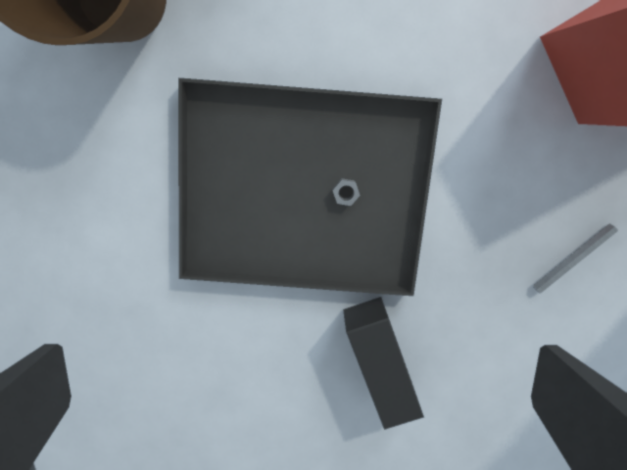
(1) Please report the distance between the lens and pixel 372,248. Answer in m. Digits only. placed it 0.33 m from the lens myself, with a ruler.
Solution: 0.33
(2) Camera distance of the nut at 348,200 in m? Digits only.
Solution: 0.313
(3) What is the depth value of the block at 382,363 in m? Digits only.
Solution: 0.314
